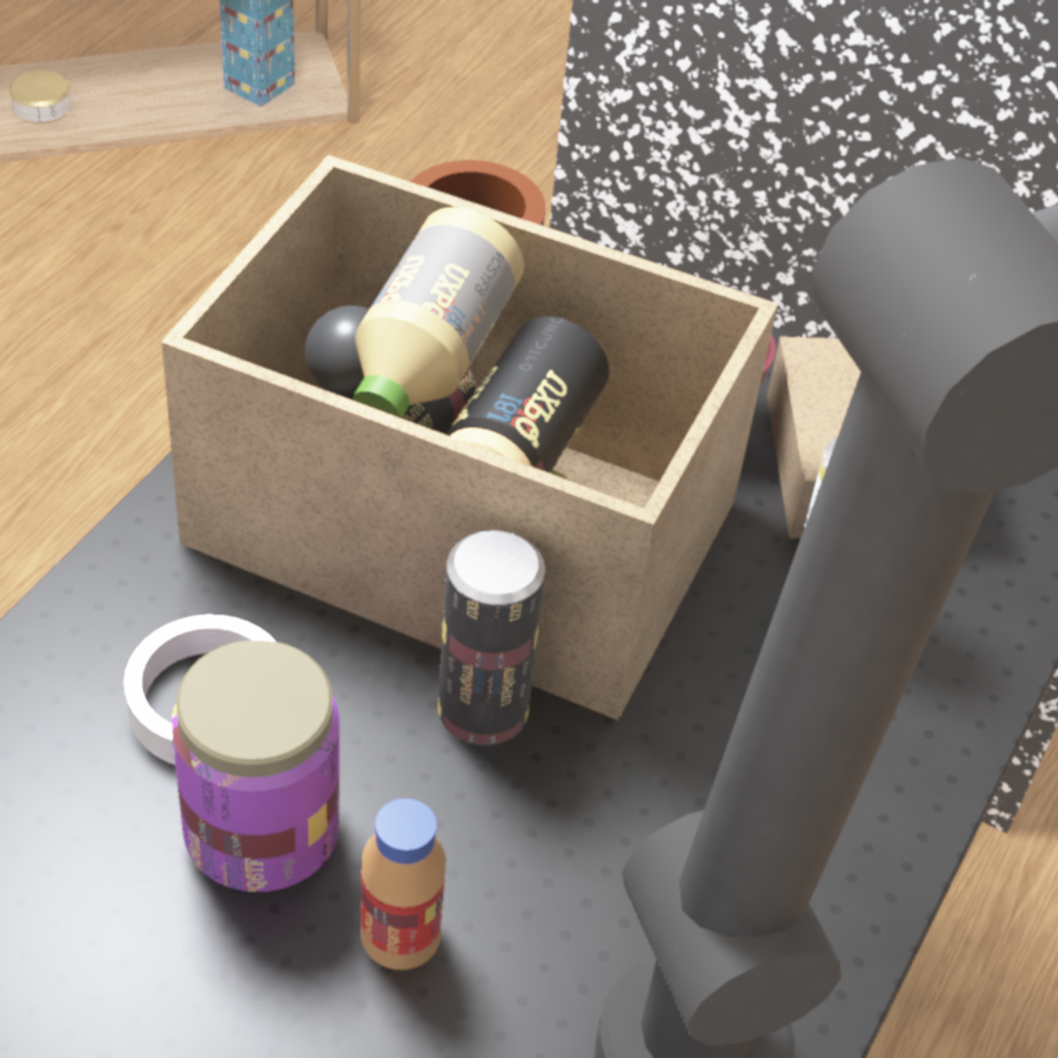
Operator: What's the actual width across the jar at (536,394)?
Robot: about 61 mm
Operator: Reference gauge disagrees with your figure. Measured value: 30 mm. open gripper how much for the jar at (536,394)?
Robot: 30 mm
